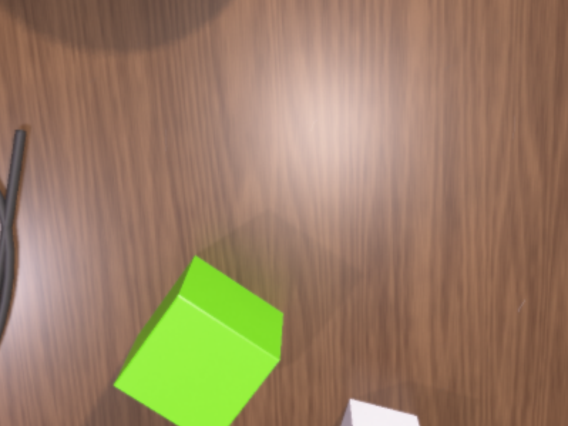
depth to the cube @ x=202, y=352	322 mm
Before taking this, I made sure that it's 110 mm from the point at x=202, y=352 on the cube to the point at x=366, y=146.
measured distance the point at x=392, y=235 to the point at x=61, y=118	151 mm
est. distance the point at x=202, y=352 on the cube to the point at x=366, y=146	110 mm
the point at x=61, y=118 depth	336 mm
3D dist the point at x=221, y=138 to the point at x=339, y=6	74 mm
